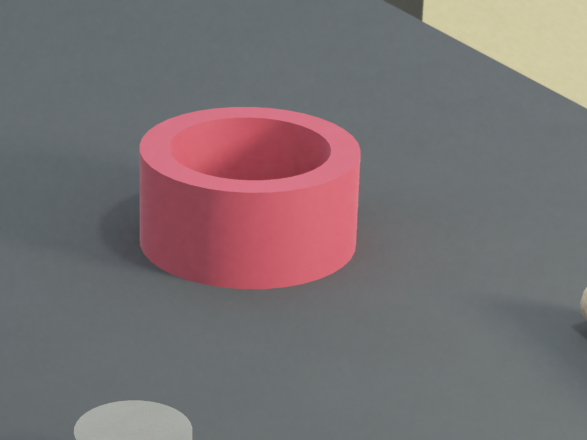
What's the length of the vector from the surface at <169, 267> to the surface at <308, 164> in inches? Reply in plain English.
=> About 3.7 inches apart.
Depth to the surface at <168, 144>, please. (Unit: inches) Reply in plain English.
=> That's 37.1 inches.
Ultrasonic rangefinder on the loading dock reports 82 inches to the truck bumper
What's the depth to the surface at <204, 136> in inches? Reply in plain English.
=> Around 38.3 inches.
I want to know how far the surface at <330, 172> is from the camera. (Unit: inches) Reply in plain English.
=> 36.2 inches or so.
